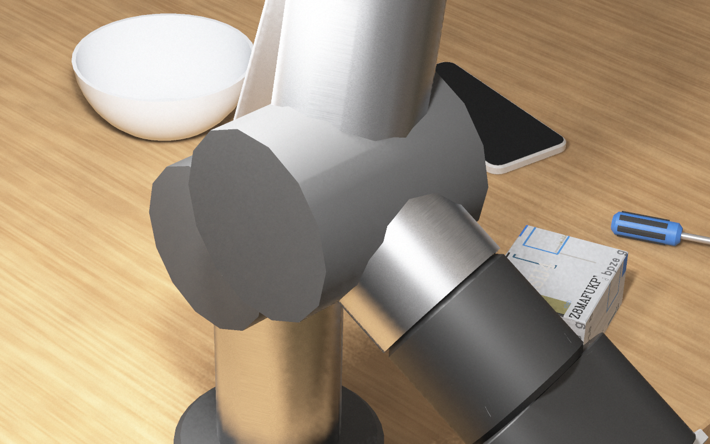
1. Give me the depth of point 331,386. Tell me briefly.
The camera is 1000mm from point 331,386.
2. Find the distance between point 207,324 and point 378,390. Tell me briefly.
Estimated: 129mm.
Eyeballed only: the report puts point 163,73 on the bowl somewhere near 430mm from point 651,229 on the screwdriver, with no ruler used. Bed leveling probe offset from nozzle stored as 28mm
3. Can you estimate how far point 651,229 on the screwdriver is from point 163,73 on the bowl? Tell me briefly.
I'd say 413mm.
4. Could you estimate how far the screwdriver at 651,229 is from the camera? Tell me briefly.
Looks like 1262mm.
